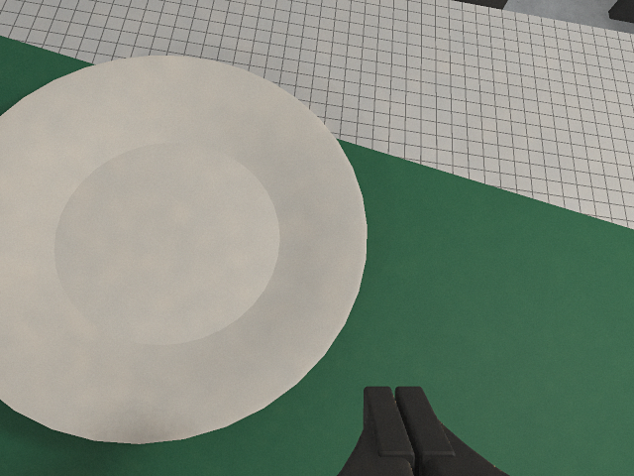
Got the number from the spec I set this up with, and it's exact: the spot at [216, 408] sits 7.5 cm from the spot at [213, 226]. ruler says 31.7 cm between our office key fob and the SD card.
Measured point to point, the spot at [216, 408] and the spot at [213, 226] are 7.5 cm apart.
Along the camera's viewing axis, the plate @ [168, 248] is 19.7 cm out.
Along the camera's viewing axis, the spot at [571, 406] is 19.9 cm out.
